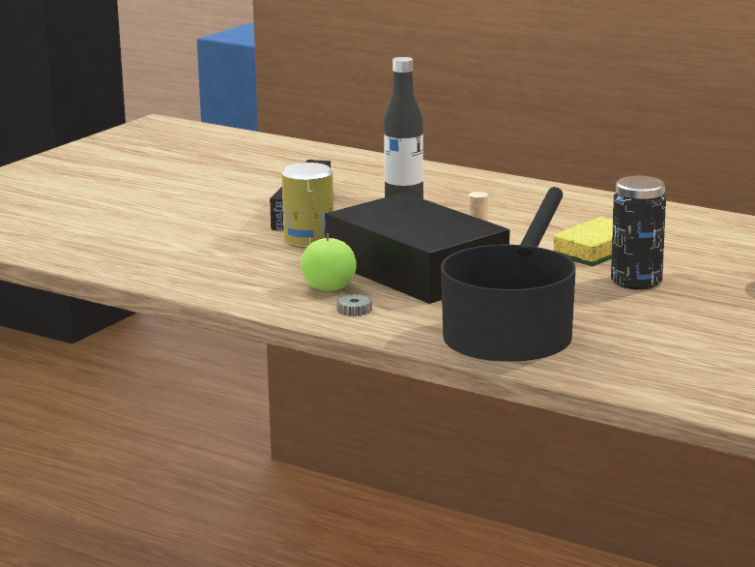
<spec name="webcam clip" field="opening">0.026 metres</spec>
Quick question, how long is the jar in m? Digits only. 0.15
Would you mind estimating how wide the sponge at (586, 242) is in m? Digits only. 0.08
